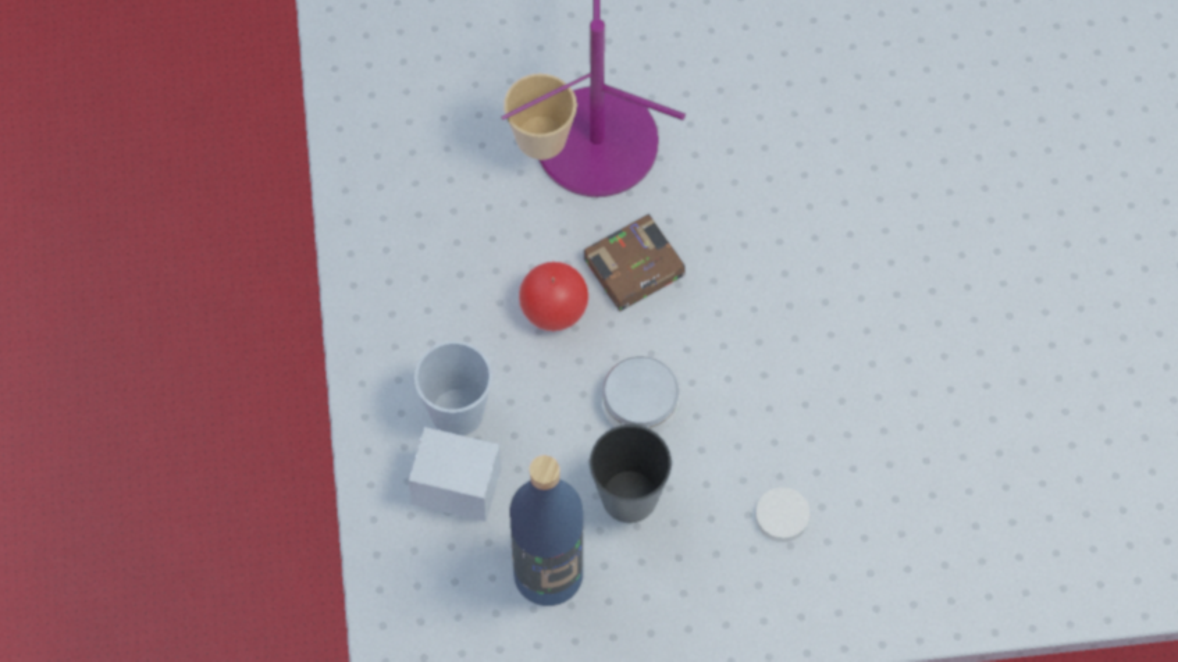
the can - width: 8 centimeters
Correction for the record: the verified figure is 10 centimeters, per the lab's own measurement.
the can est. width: 10 centimeters
